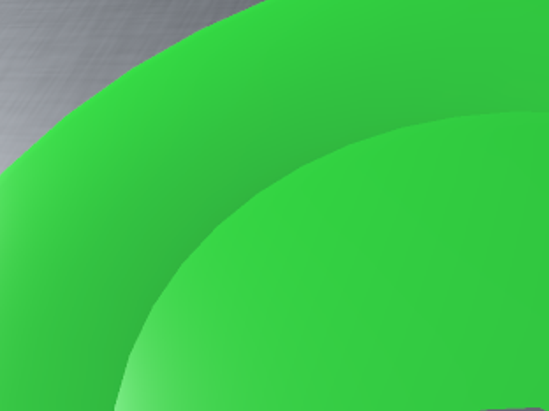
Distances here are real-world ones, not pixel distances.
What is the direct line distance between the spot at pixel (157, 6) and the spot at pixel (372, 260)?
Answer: 12.8 cm
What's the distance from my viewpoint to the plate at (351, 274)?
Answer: 15.6 cm
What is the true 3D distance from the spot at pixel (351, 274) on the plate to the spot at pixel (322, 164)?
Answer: 3.2 cm
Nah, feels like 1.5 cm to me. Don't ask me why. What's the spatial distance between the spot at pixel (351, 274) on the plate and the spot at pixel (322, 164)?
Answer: 3.2 cm
